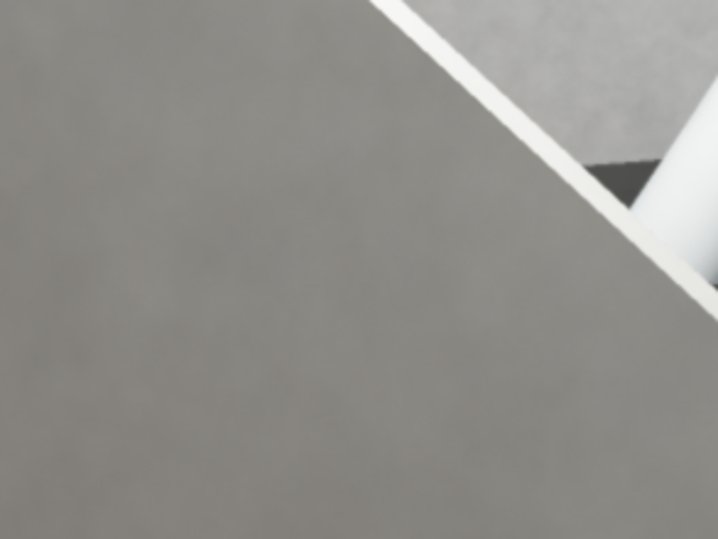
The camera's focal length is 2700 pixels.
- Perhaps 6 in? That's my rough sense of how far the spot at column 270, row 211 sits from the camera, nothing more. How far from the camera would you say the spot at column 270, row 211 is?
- 39.2 in
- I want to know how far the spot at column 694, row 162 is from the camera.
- 68.3 in
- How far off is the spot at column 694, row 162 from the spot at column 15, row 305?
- 30 in
